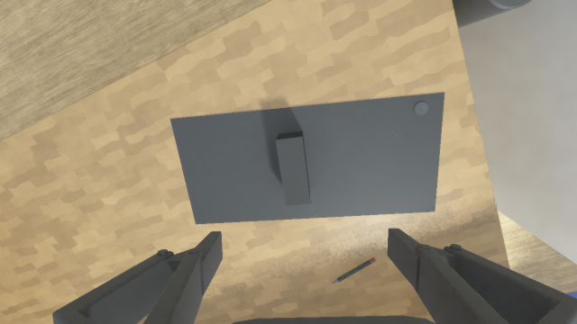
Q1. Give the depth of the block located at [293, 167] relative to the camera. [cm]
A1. Approx. 43.9 centimetres

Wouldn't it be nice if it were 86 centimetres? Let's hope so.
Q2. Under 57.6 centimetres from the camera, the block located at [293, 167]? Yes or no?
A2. Yes

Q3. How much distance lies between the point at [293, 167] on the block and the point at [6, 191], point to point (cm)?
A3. Approx. 64.8 centimetres

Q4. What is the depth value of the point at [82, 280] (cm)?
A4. Approx. 62.5 centimetres

